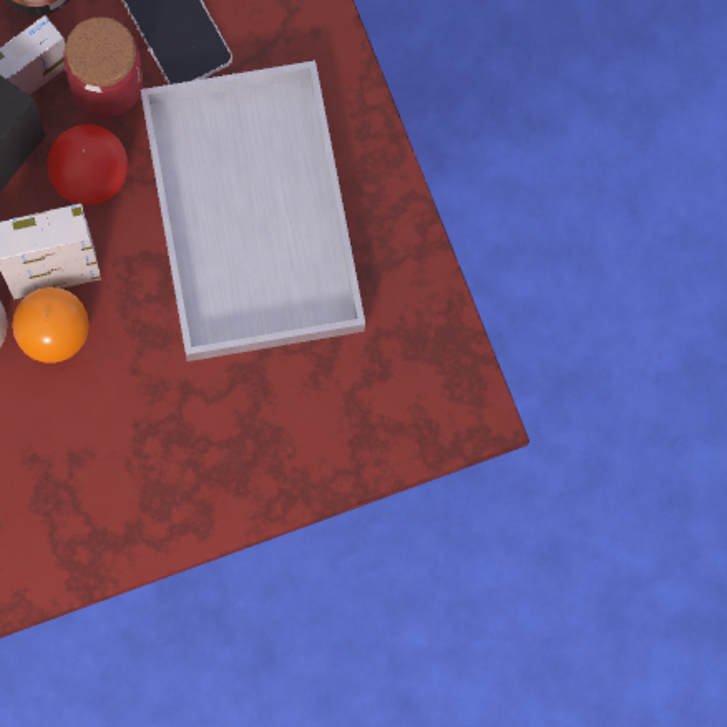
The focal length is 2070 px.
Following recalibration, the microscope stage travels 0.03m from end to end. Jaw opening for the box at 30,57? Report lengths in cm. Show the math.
Depth ≈ 214.7 cm
Endpoints: (6, 77), (61, 37)
Span in pixels = √((61 - 6)² + (77 - 37)²) = 68 px
Real span = depth · span in pixels / focal length = 214.7 · 68 / 2070 = 7.1 cm
